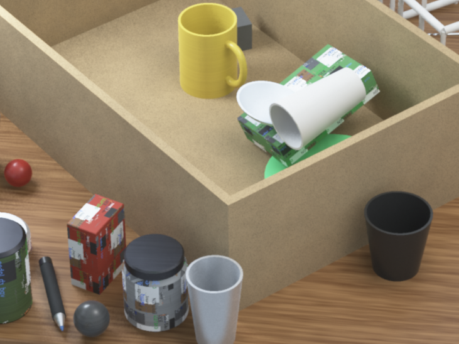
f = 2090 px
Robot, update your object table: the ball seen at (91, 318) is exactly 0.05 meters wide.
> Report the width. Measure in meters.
0.05 meters
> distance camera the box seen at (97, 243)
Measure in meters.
about 2.96 meters
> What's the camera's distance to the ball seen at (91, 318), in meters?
about 2.92 meters
